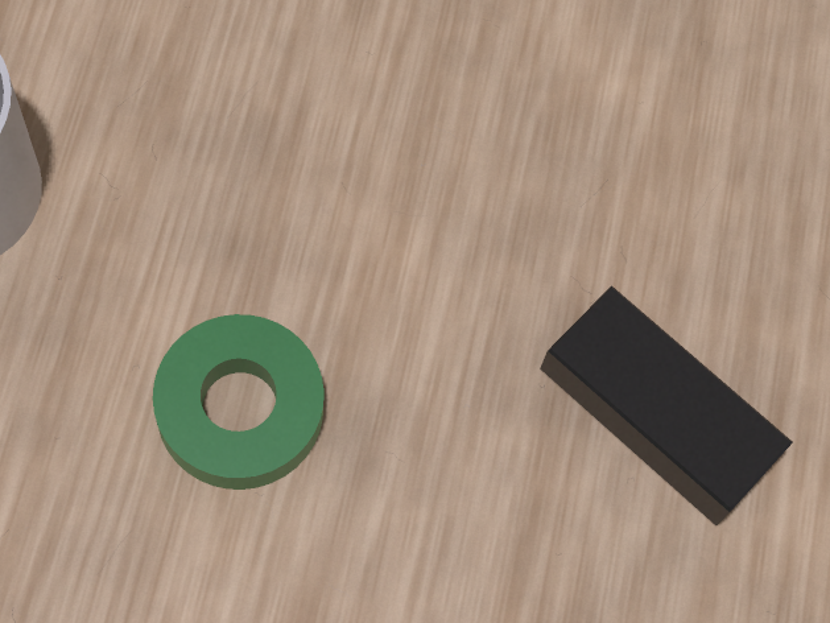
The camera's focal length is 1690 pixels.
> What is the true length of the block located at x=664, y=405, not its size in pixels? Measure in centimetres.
9.8
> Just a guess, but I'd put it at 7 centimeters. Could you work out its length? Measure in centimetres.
9.8
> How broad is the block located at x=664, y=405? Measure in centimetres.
4.6
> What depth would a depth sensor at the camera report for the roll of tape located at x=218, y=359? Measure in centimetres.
71.5
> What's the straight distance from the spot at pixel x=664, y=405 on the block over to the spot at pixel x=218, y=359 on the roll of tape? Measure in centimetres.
18.7
